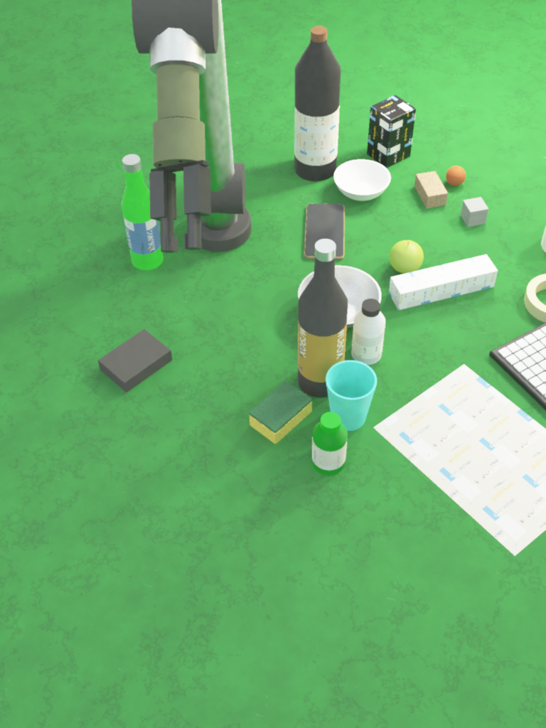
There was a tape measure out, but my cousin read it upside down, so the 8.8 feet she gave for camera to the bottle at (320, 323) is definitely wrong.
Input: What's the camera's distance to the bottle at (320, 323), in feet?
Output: 4.4 feet
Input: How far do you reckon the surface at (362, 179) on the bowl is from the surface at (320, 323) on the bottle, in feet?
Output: 2 feet
